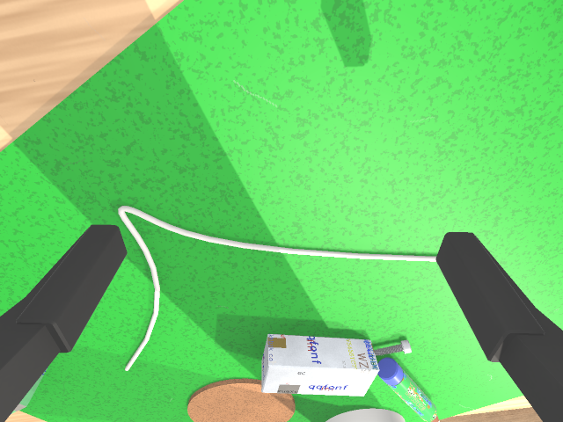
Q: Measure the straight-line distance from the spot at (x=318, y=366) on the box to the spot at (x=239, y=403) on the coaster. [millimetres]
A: 111
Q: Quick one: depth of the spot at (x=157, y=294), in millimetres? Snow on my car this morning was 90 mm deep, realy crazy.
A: 215
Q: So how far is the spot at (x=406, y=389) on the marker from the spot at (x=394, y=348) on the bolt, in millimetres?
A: 45
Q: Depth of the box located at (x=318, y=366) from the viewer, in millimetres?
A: 234
